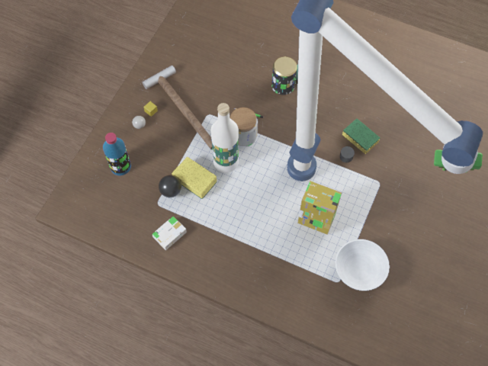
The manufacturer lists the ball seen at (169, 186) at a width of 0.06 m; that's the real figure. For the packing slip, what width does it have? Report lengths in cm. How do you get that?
True span ≈ 6.0 cm (as stated)
So the width is 6.0 cm.
